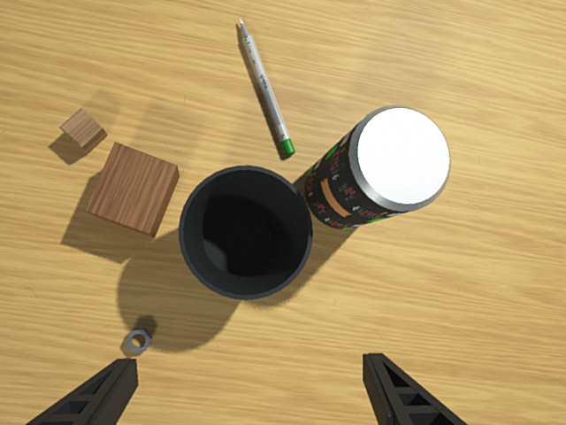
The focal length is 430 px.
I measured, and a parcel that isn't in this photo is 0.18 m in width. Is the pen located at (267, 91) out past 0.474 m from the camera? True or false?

false

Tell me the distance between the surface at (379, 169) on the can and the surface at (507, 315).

0.233 m

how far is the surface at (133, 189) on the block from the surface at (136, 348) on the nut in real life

0.118 m

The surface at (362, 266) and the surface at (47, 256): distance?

0.25 m

